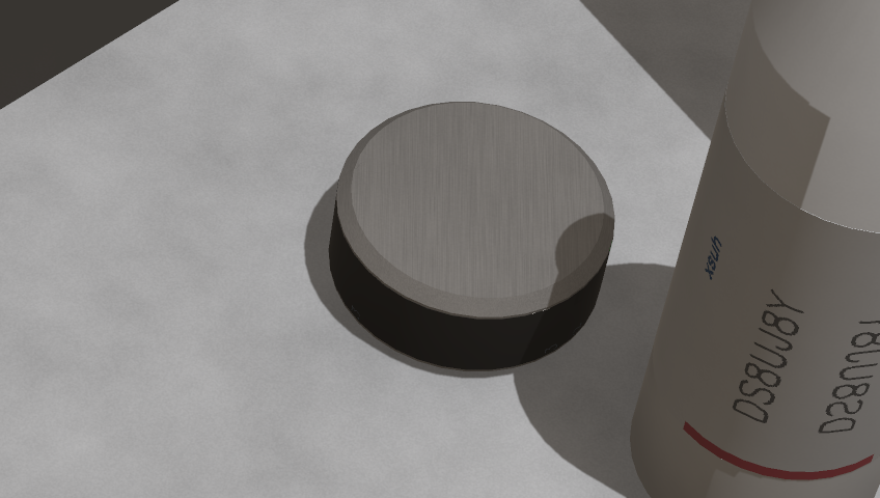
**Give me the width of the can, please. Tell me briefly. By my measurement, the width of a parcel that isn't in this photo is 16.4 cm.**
Maybe 8.3 cm.

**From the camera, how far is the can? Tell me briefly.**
Roughly 89.6 cm.

